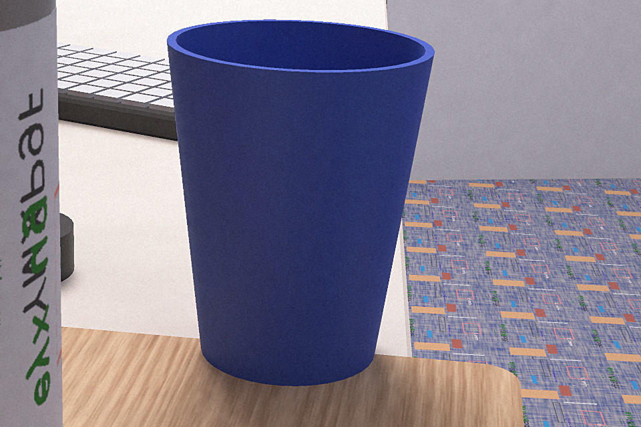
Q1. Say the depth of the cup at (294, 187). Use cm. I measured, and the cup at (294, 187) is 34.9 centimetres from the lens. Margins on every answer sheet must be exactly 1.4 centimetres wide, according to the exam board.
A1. 34.9

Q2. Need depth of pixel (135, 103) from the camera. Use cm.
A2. 63.3

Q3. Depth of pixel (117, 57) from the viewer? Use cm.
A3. 72.7

